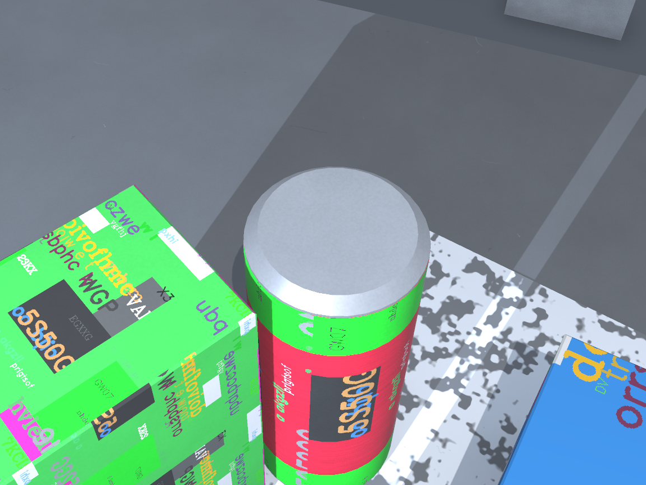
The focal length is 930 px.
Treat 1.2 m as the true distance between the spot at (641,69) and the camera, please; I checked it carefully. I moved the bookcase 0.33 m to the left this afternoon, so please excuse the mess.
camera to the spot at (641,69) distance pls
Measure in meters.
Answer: 1.2 m
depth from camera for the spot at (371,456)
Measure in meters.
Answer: 0.261 m
